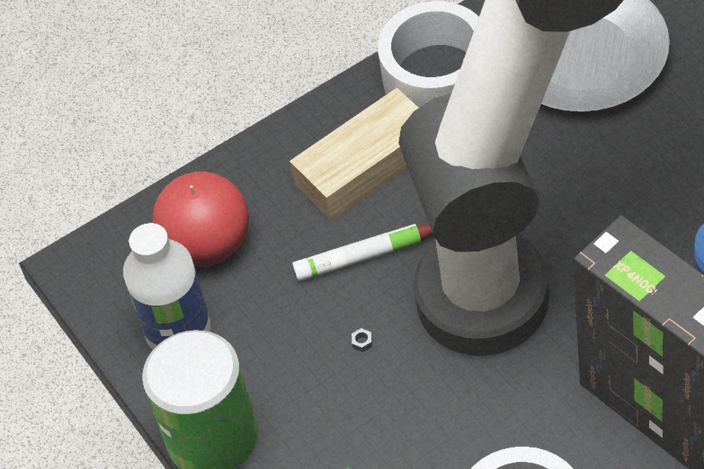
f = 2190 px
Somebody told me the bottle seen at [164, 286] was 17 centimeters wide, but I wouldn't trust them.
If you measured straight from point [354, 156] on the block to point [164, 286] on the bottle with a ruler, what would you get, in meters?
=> 0.23 metres
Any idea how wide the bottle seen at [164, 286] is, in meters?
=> 0.05 metres
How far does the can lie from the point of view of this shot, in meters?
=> 1.66 metres
